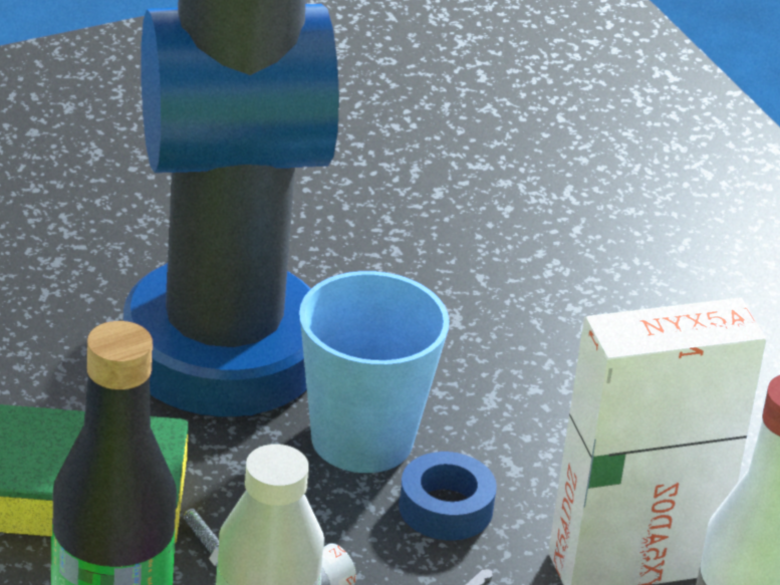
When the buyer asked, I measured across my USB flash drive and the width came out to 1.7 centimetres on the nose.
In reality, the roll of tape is 5 centimetres wide.
